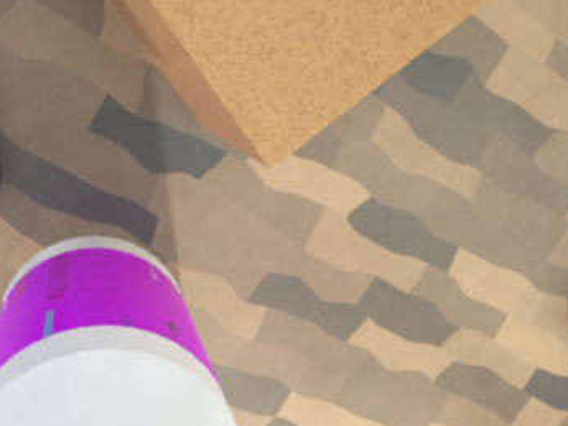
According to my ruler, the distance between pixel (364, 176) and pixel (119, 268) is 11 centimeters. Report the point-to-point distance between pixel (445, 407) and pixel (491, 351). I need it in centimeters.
3
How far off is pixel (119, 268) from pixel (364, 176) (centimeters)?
11
